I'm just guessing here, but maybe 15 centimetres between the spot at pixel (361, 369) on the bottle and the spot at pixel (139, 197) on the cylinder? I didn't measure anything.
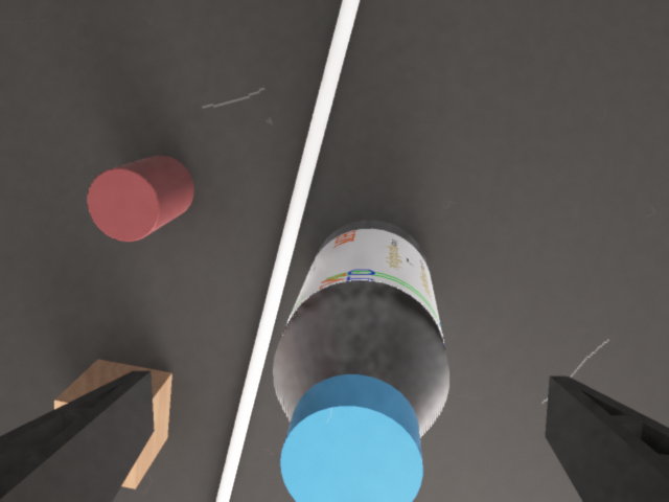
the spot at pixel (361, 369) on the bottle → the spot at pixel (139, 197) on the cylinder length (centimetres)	11.1
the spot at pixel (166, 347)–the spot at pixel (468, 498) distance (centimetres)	15.7
